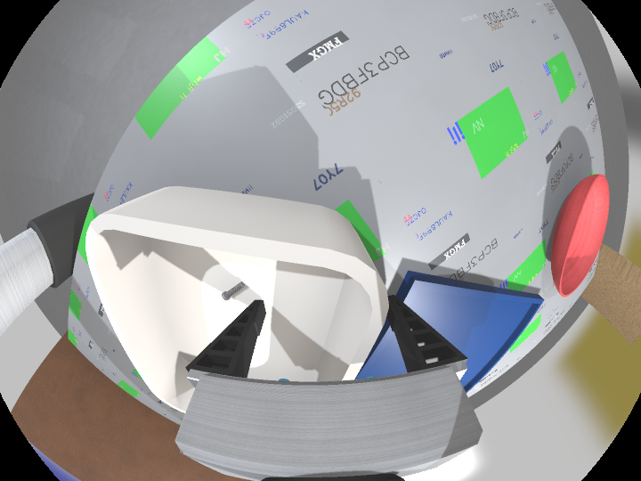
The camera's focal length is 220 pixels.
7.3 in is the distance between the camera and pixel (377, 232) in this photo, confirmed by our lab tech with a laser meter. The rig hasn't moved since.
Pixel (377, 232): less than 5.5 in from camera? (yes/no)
no
